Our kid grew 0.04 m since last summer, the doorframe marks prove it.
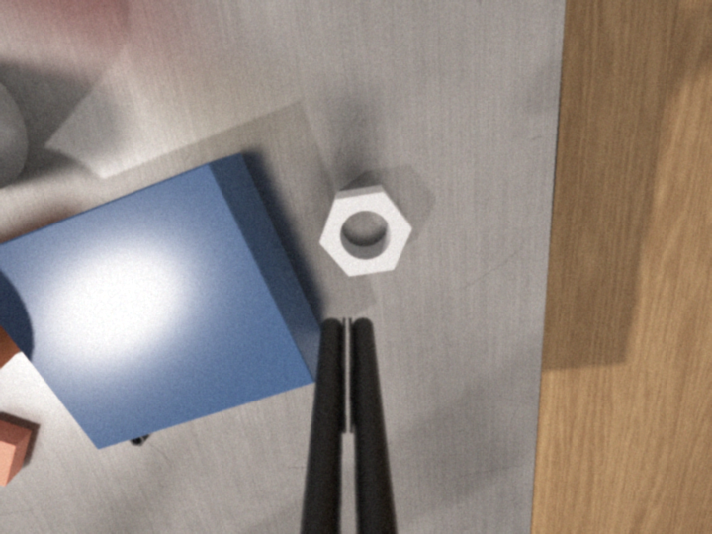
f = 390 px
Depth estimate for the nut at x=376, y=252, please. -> roughly 0.197 m
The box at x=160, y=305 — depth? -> roughly 0.171 m
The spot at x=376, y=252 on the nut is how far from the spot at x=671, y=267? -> roughly 1.057 m
